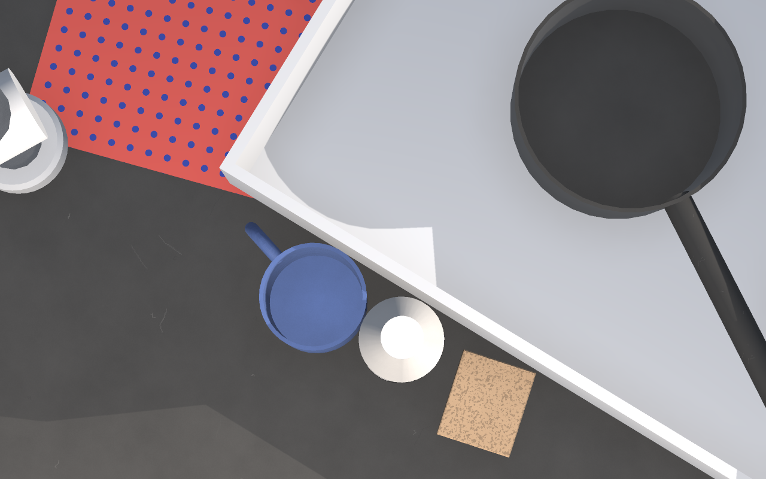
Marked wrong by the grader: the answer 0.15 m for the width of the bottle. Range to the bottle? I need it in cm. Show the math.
Actual size ≈ 6.1 cm
Edges: (363, 358), (439, 320)
Size in the image = √((439 − 363)² + (358 − 320)²) = 85 px
Focal length ≈ 2300 px
Depth = focal length × actual size / size in the image = 2300 × 6.1 / 85 = 165.1 cm
